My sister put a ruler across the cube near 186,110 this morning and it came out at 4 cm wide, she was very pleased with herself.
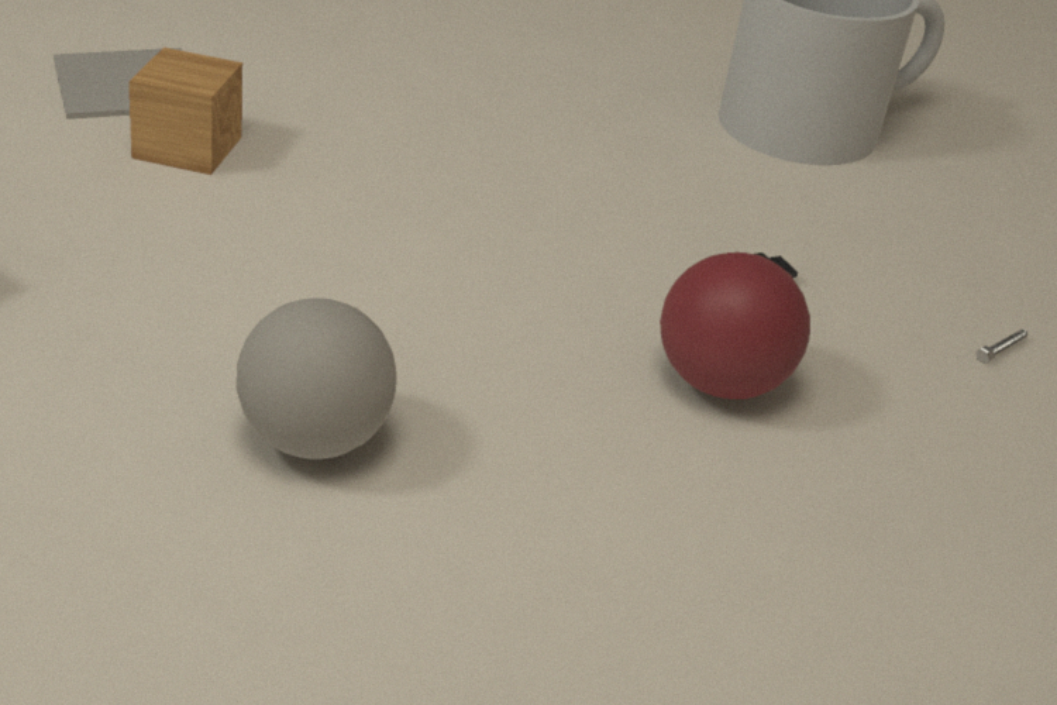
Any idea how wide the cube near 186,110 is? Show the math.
Physical size = 4.0 cm (given)
So the width is 4.0 cm.
